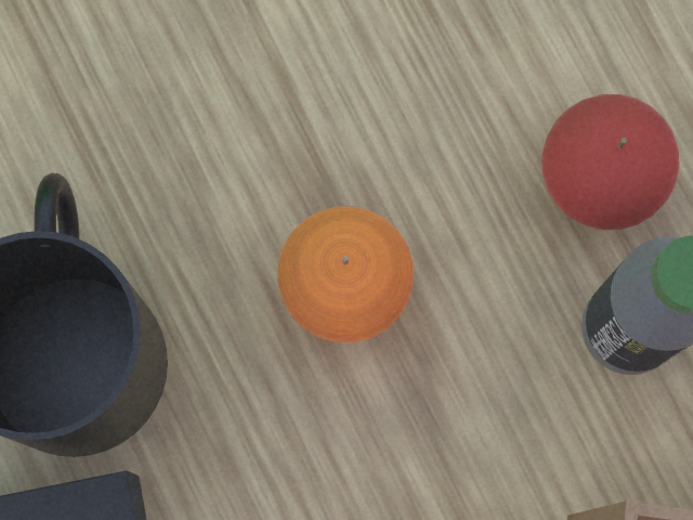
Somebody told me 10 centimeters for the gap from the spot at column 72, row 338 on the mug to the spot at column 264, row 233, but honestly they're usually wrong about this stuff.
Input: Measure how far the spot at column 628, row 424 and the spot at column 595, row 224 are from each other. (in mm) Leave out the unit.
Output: 101
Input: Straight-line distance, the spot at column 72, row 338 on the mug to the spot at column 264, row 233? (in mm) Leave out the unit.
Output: 109
